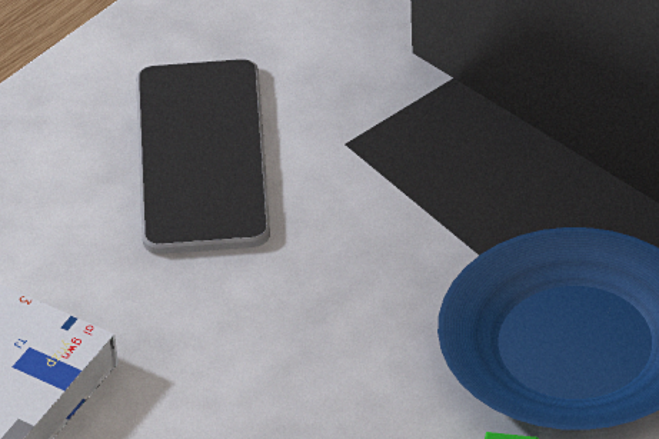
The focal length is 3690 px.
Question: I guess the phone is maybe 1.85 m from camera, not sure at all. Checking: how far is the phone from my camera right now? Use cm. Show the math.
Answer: Physical size: about 7.2 cm
Opposite edges: (139, 160), (263, 152)
Apparent size = sqrt((263 - 139)^2 + (160 - 152)^2) = 124 px
Depth = focal length * physical size / apparent size = 3690 * 7.2 / 124 = 214.3 cm
